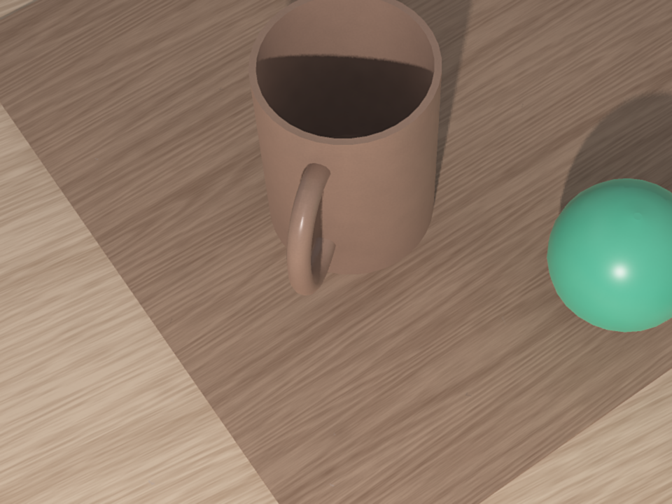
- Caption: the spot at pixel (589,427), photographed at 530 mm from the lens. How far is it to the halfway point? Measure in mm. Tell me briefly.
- Going by the figure you gave, it's 265 mm.
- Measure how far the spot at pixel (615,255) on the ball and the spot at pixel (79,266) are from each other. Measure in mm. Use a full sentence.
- The Euclidean distance from the spot at pixel (615,255) on the ball to the spot at pixel (79,266) measures 234 mm.
